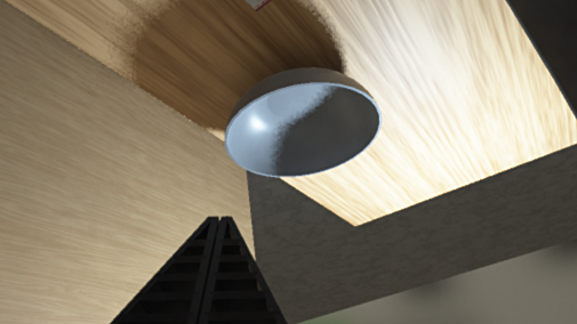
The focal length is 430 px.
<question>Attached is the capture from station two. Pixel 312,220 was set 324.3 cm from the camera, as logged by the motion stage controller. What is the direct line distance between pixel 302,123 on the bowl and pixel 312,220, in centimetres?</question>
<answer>261.7 cm</answer>
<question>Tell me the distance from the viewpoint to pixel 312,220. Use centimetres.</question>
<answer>324.3 cm</answer>
